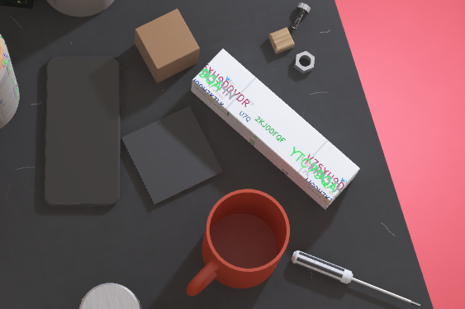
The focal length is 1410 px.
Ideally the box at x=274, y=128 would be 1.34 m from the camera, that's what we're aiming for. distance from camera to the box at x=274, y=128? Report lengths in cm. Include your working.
True size ≈ 5.4 cm
Edges: (255, 148), (291, 108)
Size in the image = √((291 - 255)² + (148 - 108)²) = 54 px
Depth = focal length × true size / size in the image = 1410 × 5.4 / 54 = 141.0 cm
